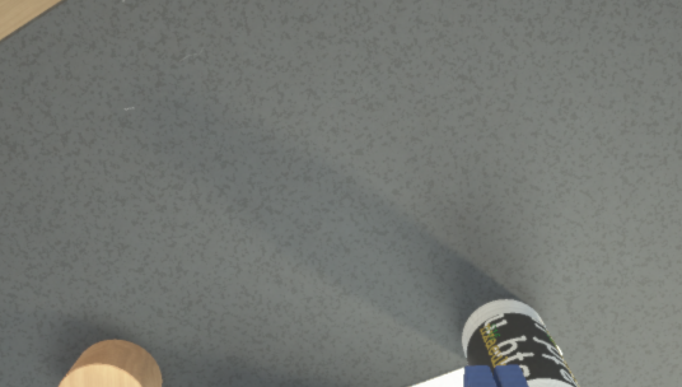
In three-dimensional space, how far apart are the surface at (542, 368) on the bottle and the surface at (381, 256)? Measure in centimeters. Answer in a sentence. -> From the surface at (542, 368) on the bottle to the surface at (381, 256) it is 9.7 centimeters.
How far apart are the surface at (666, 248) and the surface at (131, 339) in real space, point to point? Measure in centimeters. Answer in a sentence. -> In the real scene, the surface at (666, 248) and the surface at (131, 339) are separated by 28.1 centimeters, point to point.
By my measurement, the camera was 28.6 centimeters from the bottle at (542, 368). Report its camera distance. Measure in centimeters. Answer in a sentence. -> The distance from the camera to the bottle at (542, 368) is 28.6 centimeters.
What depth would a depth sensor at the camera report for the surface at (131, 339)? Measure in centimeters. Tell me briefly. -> The depth at the surface at (131, 339) is 36.2 centimeters.
